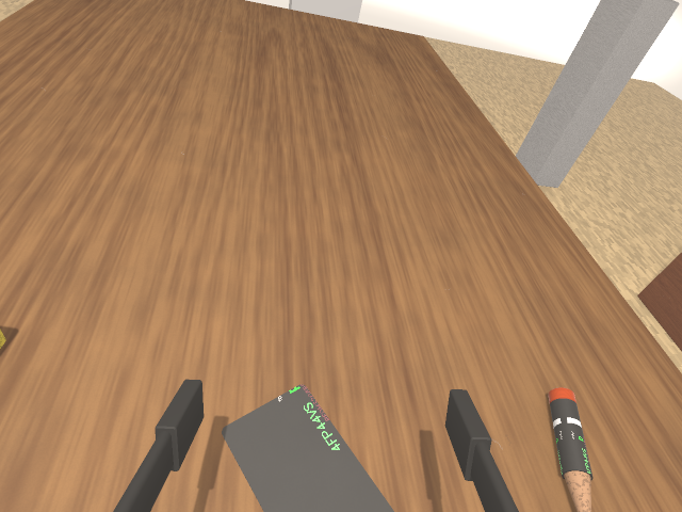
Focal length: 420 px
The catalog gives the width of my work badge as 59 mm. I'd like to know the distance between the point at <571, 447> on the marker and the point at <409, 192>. 269 mm
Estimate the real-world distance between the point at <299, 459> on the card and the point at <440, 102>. 566 mm
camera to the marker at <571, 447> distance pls 245 mm
